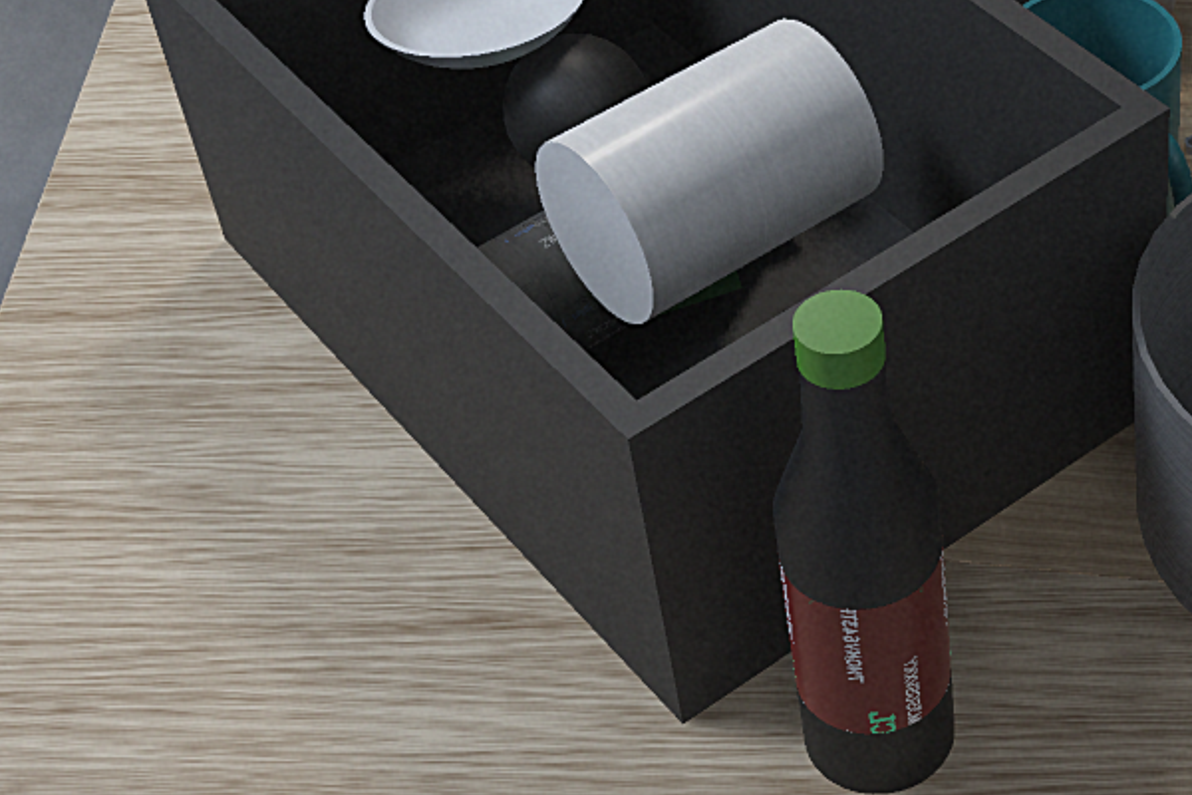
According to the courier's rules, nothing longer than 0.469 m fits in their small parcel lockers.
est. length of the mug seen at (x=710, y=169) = 0.133 m
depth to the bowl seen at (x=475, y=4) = 1.21 m
